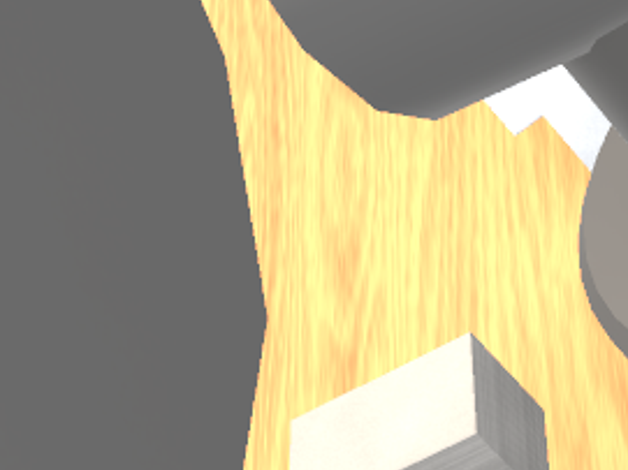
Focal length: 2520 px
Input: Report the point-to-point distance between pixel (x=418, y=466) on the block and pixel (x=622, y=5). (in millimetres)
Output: 140 mm.
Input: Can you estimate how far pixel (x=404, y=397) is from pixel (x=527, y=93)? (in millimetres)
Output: 87 mm.
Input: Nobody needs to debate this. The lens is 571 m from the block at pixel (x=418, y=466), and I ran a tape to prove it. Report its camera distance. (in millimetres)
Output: About 571 mm, going by the photo. Is 571 m a typo?
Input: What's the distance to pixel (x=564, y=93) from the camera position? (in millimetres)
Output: 626 mm.
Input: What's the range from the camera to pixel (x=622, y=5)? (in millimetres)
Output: 474 mm.
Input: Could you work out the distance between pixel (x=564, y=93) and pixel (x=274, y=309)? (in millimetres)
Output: 118 mm.
